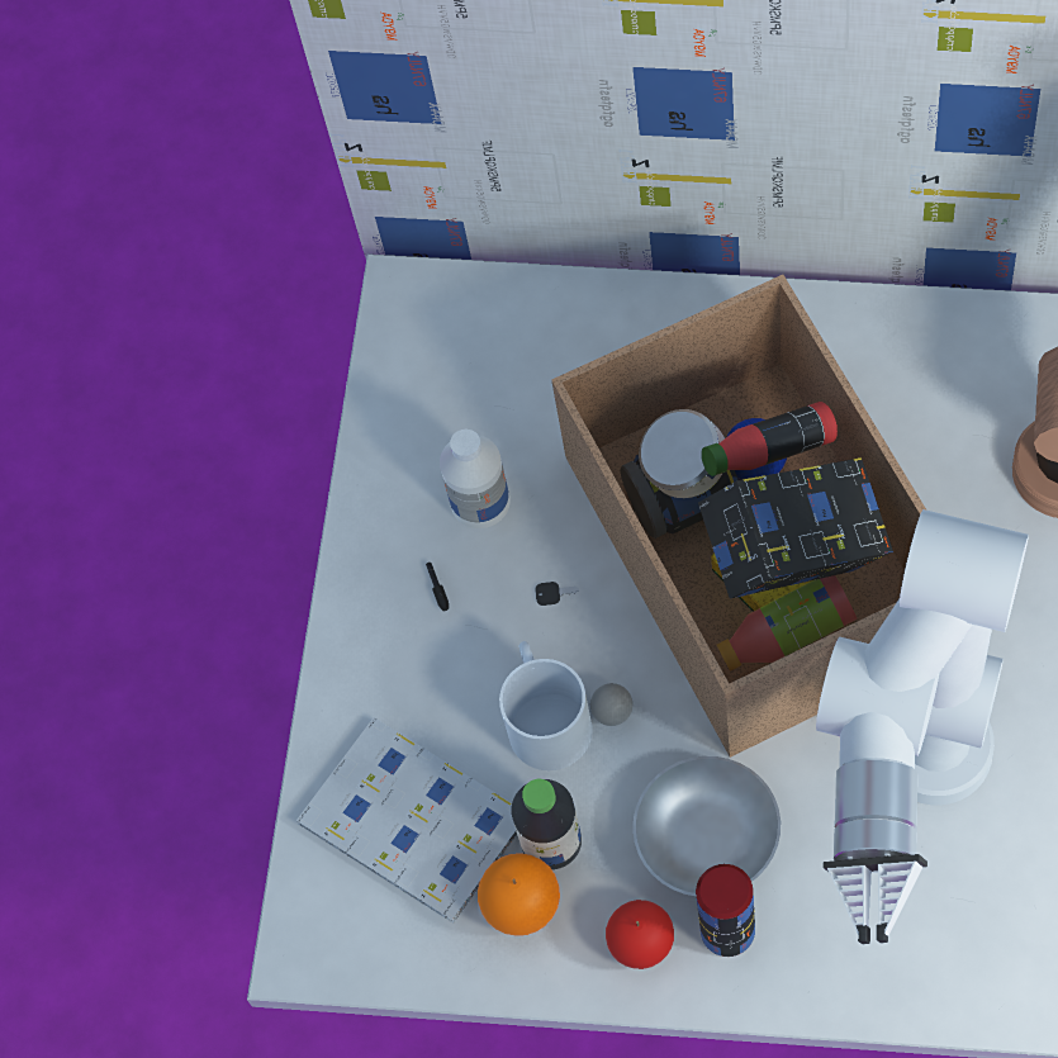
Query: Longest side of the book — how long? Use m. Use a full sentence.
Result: The longest visible dimension of the book is 0.19 m.
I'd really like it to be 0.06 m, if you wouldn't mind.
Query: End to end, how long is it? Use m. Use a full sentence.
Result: The overall length of the book works out to 0.19 m.
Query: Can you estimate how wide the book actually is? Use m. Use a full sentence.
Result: The book measures 0.13 m across.
